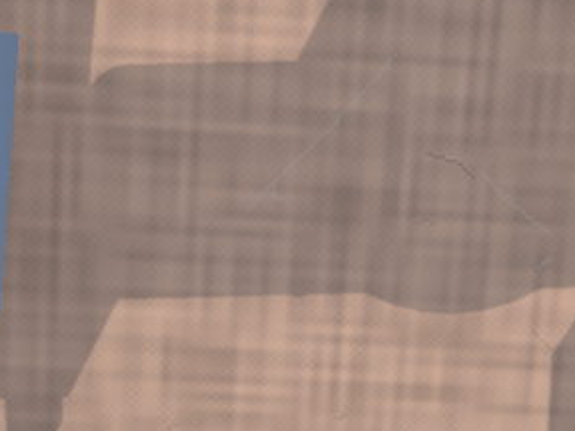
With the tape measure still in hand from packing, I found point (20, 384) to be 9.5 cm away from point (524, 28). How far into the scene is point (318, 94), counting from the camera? Approximately 13 cm.
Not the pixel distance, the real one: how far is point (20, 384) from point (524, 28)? 9.5 cm.
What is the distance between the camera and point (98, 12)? Approximately 12.6 cm.
